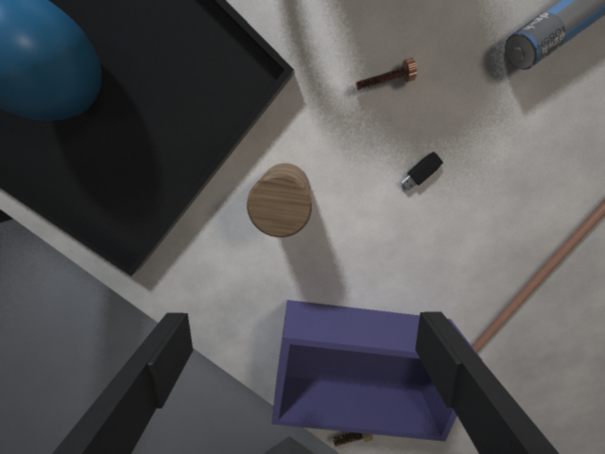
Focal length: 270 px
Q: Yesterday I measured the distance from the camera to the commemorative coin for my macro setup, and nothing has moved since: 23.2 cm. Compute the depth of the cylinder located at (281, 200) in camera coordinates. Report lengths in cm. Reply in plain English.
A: Estimated at 13.7 cm.
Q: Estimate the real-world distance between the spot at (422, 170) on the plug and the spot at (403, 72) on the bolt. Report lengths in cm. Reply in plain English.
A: approx 5.9 cm
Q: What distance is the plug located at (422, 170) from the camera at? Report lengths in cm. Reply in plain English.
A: I'd say 17.7 cm.
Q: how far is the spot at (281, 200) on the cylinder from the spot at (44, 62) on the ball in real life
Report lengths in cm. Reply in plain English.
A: Somewhere around 11.9 cm.
